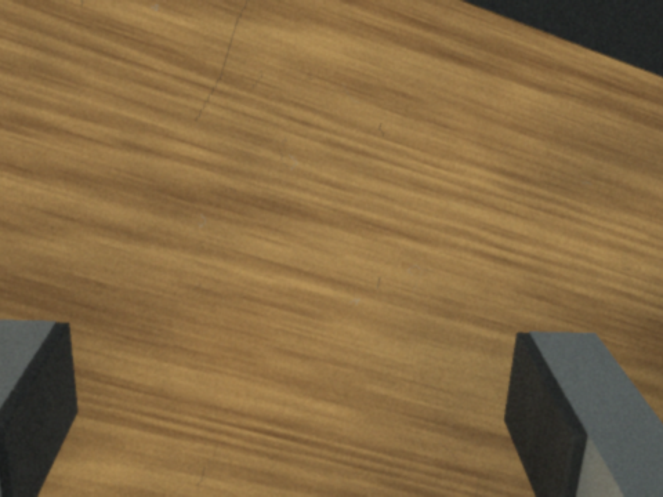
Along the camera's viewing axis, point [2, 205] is 19.1 cm out.
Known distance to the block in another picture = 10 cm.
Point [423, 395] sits 21.2 cm from the camera.
